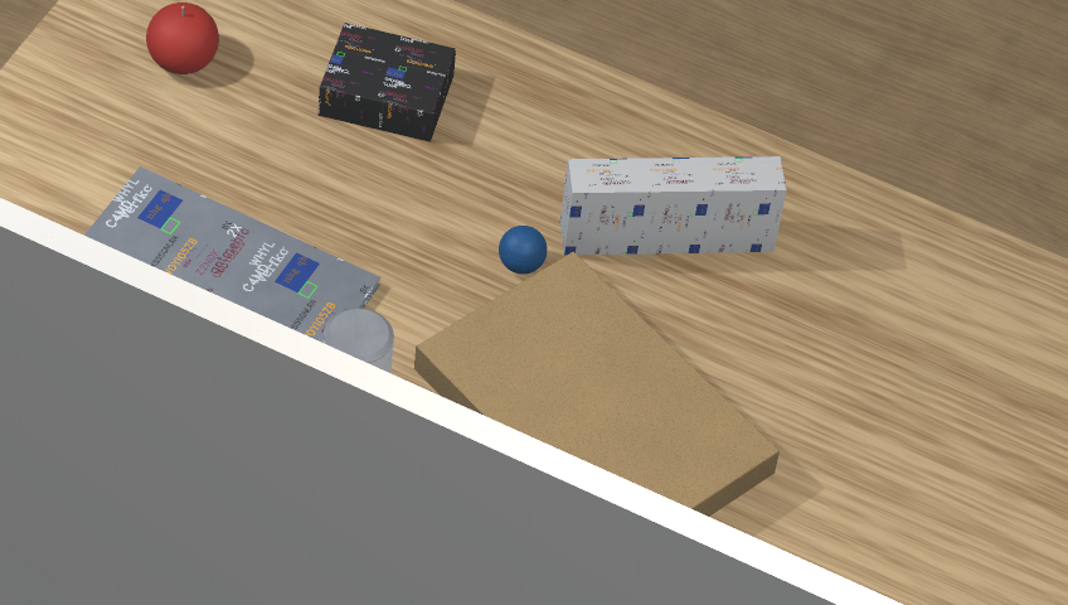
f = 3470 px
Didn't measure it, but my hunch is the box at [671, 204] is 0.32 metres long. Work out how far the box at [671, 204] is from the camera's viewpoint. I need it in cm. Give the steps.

Actual size ~ 17.9 cm
Opposite edges: (562, 207), (782, 204)
Apparent size = sqrt((782 - 562)**2 + (207 - 204)**2) = 220 px
Distance from the camera = focal length * actual size / apparent size = 3470 * 17.9 / 220 = 282.3 cm
